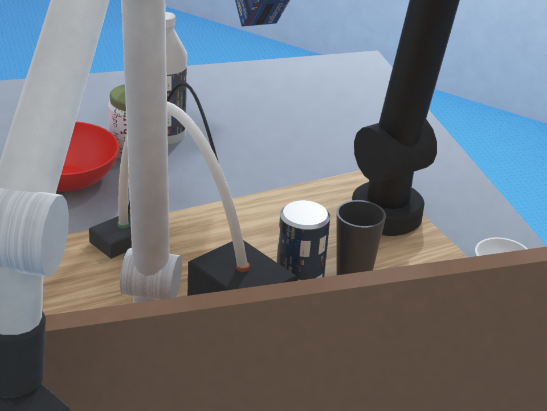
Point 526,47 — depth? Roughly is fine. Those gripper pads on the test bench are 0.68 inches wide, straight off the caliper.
148 inches
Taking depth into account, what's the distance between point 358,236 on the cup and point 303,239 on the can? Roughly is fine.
3 inches
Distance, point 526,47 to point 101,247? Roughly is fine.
99 inches
